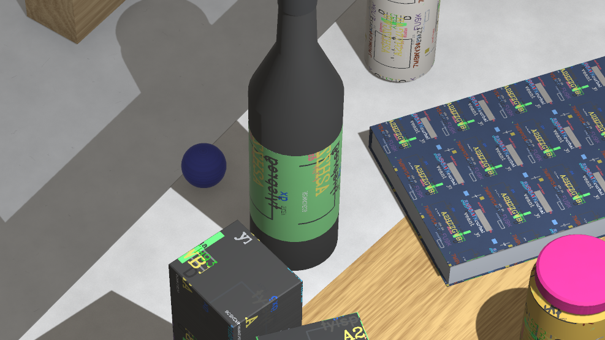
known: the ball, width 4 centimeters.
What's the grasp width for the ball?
4 centimeters

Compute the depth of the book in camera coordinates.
177 centimeters

